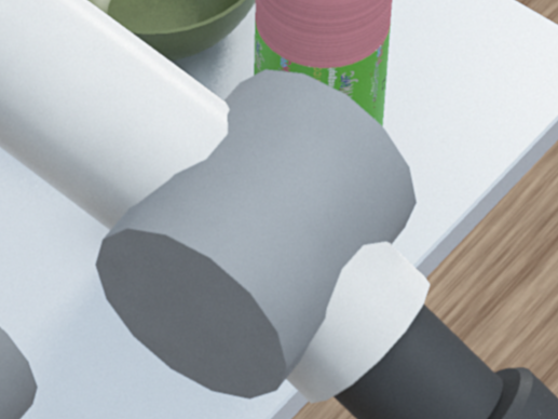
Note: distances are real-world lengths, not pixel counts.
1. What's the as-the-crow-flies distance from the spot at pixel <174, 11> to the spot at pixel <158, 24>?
1.7 centimetres
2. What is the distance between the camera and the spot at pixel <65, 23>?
121.1 centimetres
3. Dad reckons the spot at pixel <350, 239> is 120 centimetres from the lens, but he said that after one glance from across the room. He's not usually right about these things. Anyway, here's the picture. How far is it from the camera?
118.7 centimetres
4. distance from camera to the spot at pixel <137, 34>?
186.6 centimetres
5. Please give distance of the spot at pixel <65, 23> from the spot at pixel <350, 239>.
15.9 centimetres
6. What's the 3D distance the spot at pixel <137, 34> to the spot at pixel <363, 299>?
70.7 centimetres
